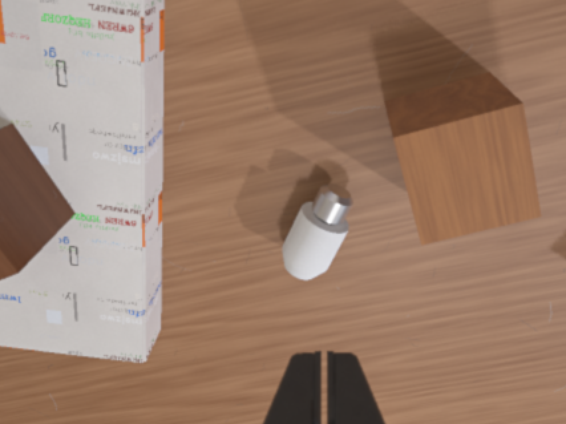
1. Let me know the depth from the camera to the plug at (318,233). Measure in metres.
0.222 meters
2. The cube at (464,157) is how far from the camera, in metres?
0.178 meters
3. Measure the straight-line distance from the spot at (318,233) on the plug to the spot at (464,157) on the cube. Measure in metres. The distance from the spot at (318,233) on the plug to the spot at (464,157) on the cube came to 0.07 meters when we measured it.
0.07 meters
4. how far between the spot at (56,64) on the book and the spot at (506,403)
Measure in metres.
0.267 meters
